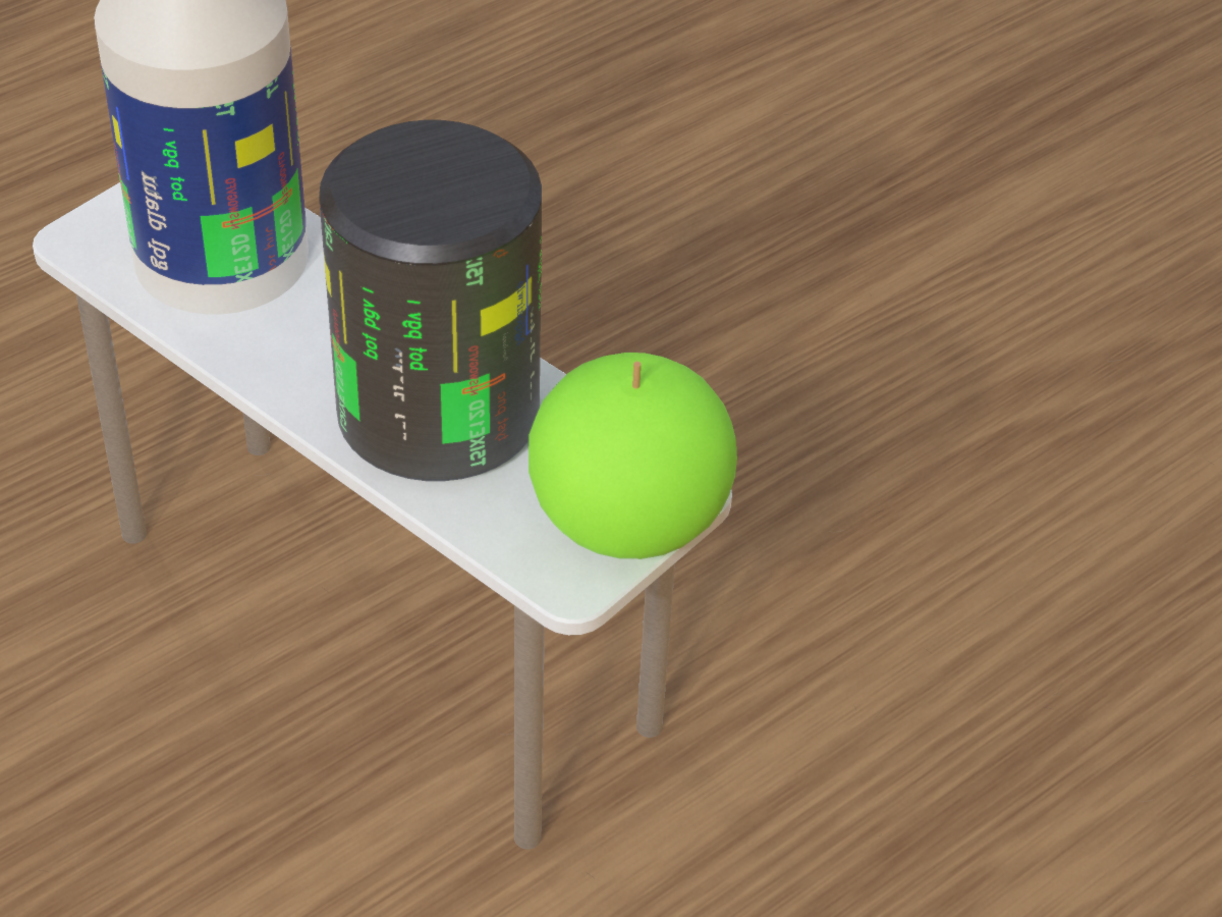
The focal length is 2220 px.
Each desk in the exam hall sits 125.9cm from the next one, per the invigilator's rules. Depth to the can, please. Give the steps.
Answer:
True size ≈ 12.6 cm
Edge pixels: (430, 120), (430, 480)
Size in the image = 480 − 120 = 360 px
Depth = focal length × true size / size in the image = 2220 × 12.6 / 360 = 77.7 cm
